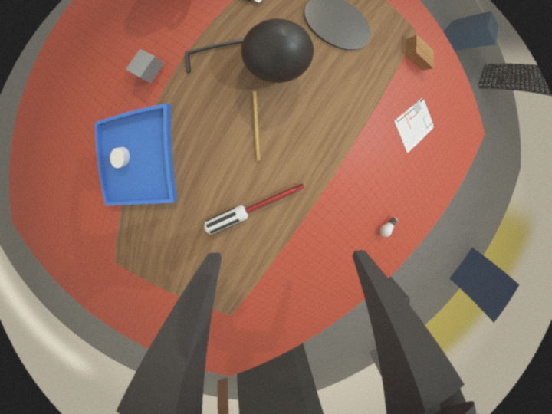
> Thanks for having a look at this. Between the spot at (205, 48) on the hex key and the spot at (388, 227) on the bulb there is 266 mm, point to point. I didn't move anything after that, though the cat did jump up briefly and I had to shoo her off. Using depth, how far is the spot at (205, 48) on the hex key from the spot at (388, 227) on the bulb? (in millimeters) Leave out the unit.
266
